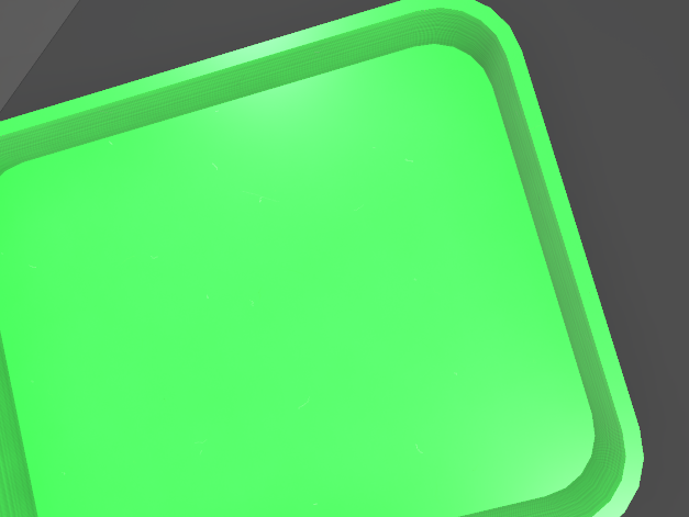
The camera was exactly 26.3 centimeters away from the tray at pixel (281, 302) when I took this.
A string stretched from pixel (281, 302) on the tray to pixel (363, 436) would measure 6.4 centimeters.
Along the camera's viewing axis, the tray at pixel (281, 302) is 26.3 centimeters out.
